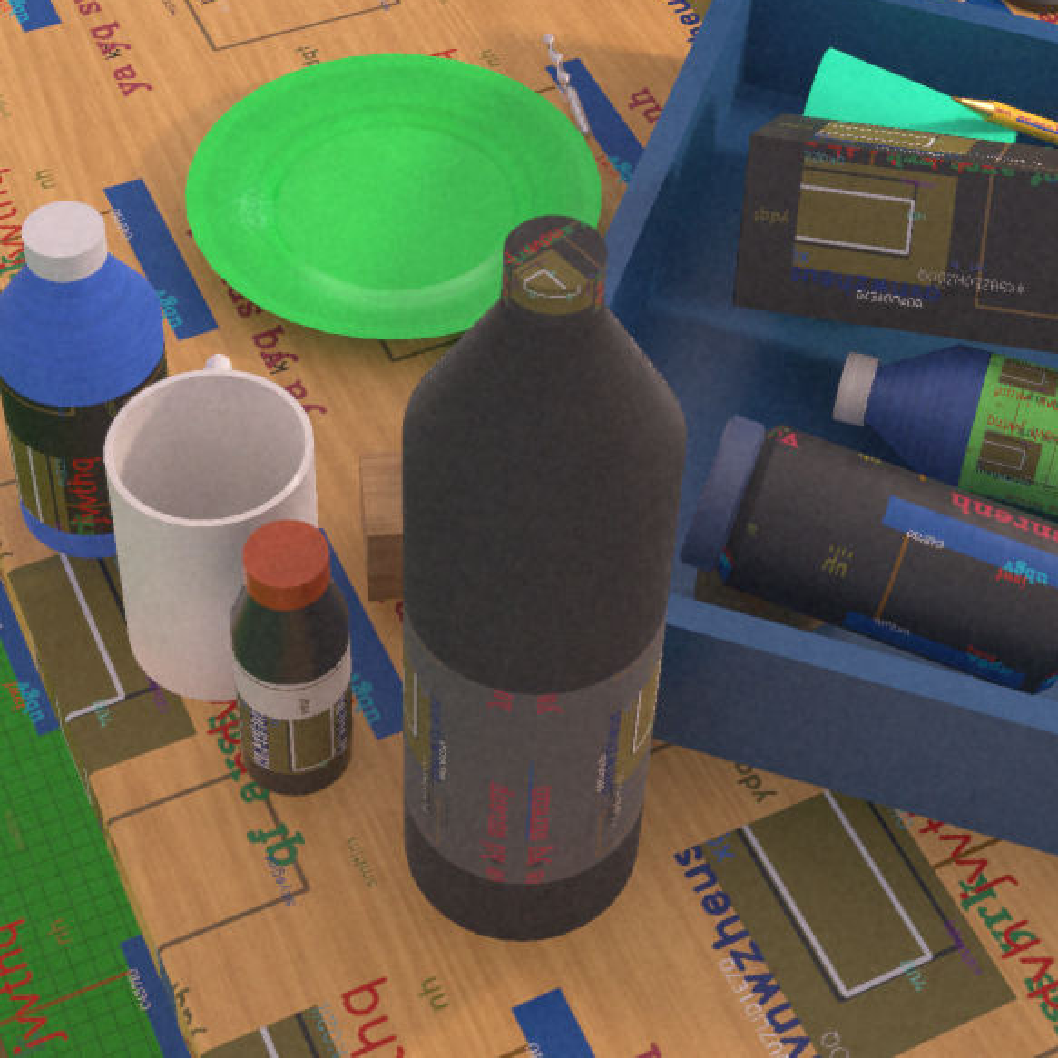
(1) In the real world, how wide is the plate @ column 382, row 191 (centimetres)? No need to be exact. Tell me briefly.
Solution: Probably around 19 cm.
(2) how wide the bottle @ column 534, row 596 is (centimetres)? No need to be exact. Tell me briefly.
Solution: Maybe 8 cm.
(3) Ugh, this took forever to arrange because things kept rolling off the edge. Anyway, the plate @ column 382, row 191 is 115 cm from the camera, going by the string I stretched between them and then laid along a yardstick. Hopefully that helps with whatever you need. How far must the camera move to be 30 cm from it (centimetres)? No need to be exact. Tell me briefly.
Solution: That comes to 85 cm.
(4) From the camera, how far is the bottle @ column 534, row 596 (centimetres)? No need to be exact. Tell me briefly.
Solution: 74 cm from the camera.
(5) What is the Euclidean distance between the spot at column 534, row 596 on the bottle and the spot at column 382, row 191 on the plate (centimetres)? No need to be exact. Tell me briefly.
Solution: 44 cm
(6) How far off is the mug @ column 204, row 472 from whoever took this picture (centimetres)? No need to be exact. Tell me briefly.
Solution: Depth: 96 cm.
